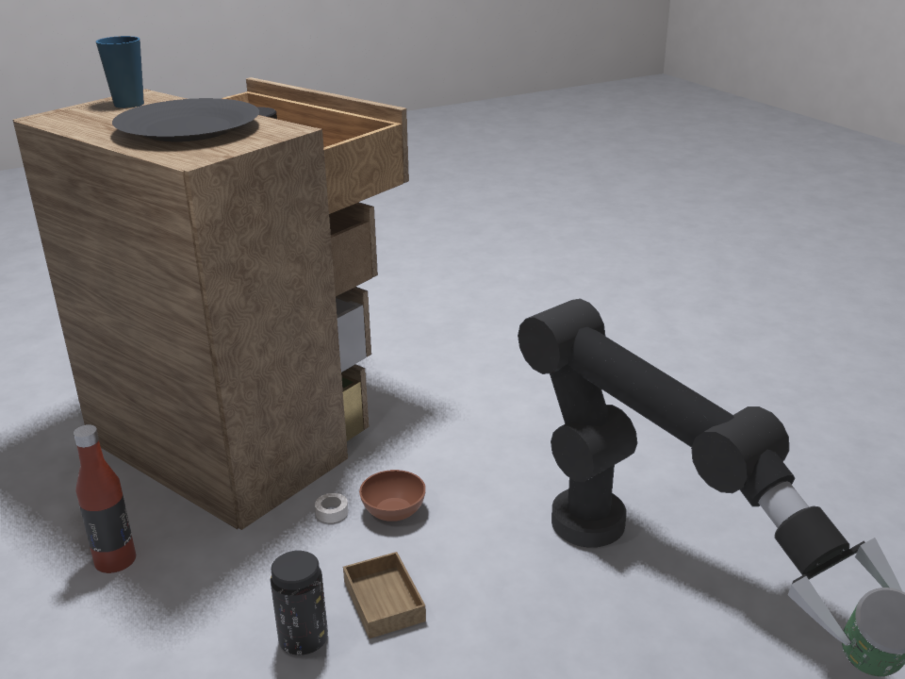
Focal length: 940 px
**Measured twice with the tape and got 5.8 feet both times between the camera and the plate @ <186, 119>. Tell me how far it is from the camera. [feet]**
5.8

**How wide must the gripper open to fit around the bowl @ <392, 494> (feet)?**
0.4

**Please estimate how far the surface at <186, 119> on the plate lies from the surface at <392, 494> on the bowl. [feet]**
2.8

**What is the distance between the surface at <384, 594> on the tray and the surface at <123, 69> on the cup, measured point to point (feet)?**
3.7

